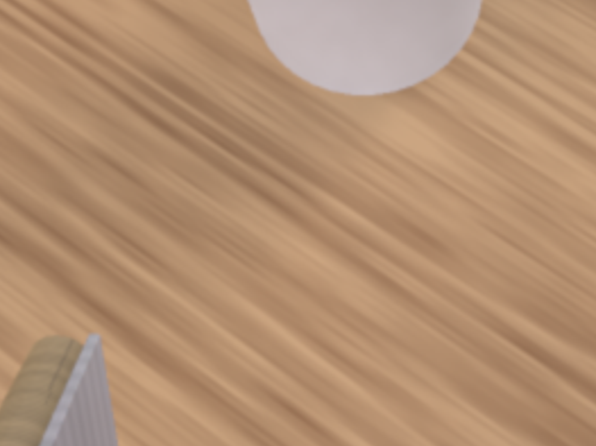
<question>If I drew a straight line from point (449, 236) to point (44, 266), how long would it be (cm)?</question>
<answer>I'd say 11.1 centimeters.</answer>
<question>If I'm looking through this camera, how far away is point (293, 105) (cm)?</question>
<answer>Depth: 26.9 centimeters.</answer>
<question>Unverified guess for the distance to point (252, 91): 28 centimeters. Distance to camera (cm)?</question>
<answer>I'd estimate 27.2 centimeters.</answer>
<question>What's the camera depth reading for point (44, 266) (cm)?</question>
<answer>Maybe 26.6 centimeters.</answer>
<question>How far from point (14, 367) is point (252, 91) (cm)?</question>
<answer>roughly 9.9 centimeters</answer>
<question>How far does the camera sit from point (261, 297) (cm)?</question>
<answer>The depth is 25.6 centimeters.</answer>
